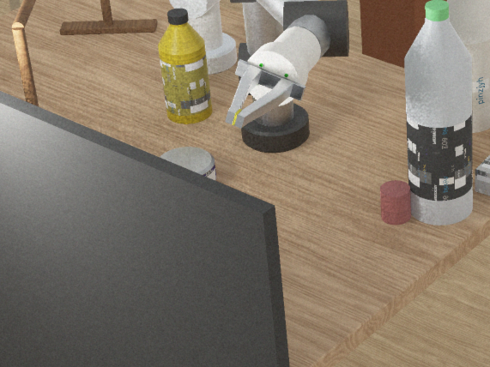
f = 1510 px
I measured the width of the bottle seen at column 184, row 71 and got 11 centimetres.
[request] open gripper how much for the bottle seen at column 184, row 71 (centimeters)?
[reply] 11 centimetres
